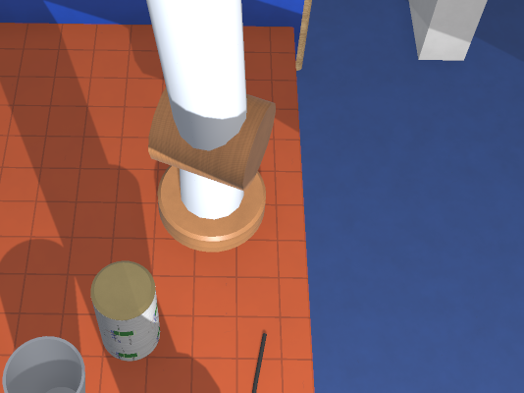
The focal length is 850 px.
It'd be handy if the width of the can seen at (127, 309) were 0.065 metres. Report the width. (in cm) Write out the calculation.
Distance from the camera: about 85.9 cm
Edges: (96, 316), (156, 306)
Apparent size = sqrt((156 - 96)^2 + (316 - 306)^2) = 61 px
Real size = distance from the camera * apparent size / focal length = 85.9 * 61 / 850 = 6.2 cm
